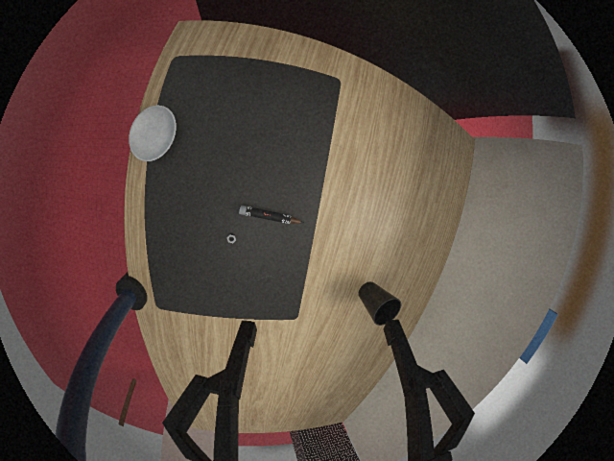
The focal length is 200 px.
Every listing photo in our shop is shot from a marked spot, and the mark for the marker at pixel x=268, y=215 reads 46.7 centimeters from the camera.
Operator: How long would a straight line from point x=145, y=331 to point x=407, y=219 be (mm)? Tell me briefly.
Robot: It comes to 978 mm.
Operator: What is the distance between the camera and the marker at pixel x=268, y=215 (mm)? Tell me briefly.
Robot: 467 mm, going by the figure you gave.
